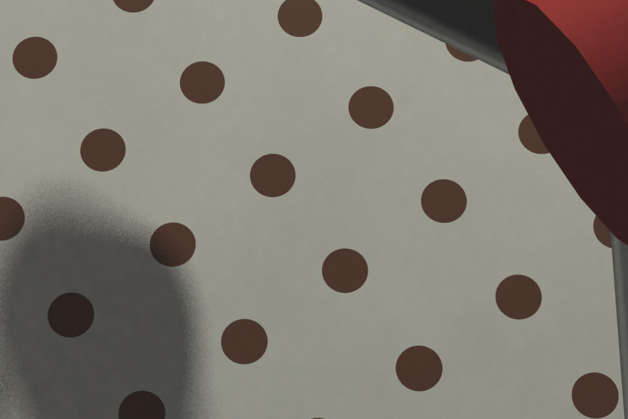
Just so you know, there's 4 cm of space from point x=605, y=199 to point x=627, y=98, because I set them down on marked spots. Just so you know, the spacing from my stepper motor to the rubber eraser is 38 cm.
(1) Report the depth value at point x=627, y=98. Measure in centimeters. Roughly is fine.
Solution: 39 cm
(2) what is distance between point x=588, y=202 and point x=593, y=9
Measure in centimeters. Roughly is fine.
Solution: 5 cm
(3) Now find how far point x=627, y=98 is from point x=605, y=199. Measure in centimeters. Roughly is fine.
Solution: 4 cm
